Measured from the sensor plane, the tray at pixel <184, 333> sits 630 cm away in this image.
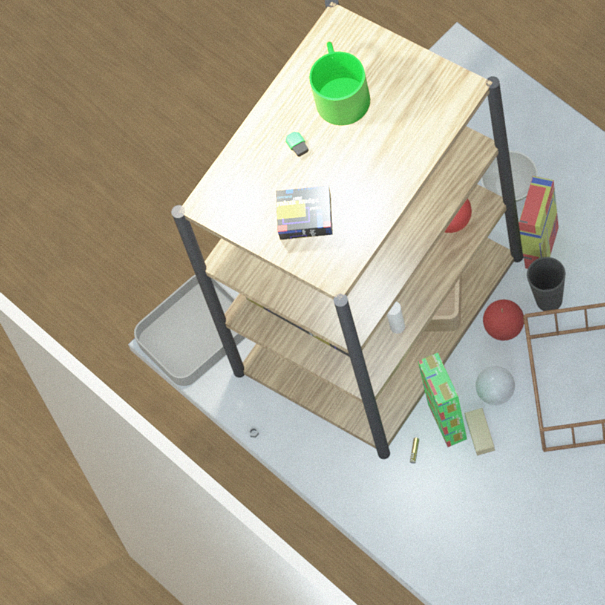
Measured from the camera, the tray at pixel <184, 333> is 630 cm away.
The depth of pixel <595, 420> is 607 cm.
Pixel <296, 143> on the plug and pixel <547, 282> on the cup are 93 cm apart.
